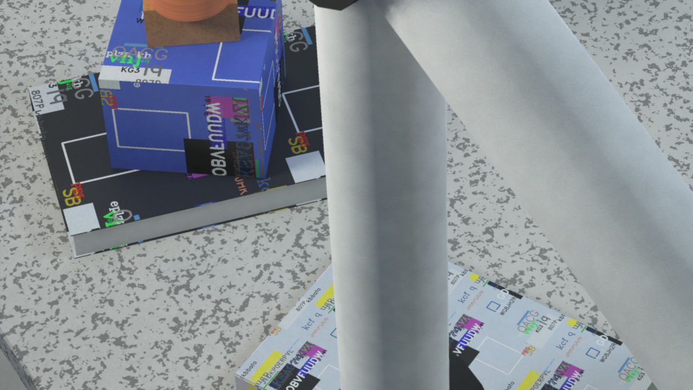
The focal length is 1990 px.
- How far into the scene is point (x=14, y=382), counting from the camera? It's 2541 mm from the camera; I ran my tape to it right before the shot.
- 2541 mm.
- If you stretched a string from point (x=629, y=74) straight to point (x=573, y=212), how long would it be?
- Approximately 933 mm.
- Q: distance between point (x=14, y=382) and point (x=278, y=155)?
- Approximately 907 mm.
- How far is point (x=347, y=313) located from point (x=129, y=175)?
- Approximately 572 mm.
